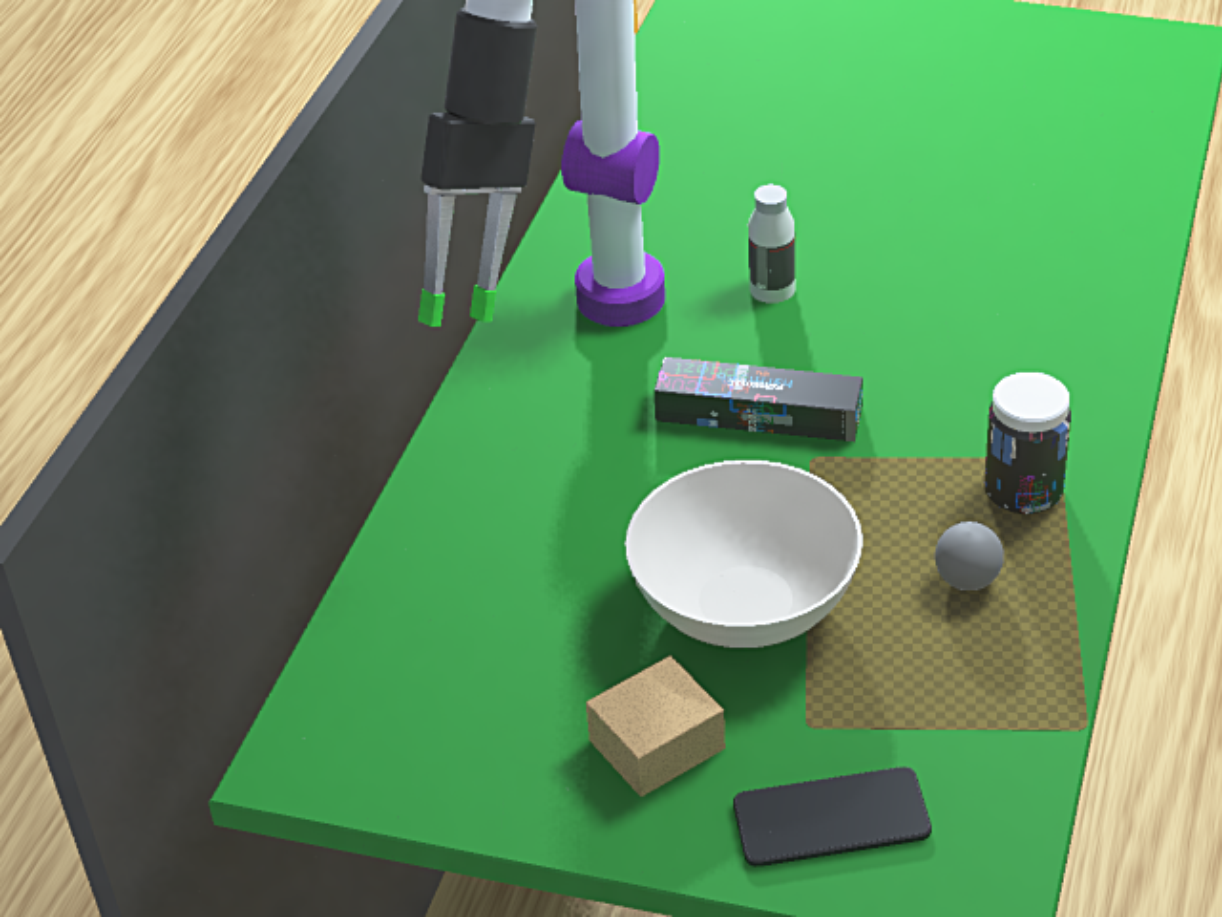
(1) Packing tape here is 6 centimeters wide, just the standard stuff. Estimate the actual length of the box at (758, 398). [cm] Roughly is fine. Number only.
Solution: 18
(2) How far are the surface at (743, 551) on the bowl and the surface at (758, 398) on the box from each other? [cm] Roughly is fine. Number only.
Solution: 17
